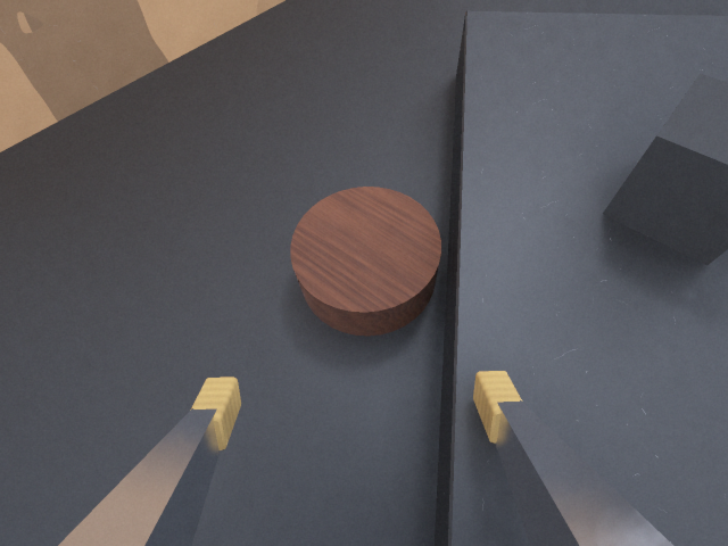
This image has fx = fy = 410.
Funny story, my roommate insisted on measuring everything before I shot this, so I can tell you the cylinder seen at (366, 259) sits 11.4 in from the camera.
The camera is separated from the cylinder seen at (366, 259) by 11.4 in.
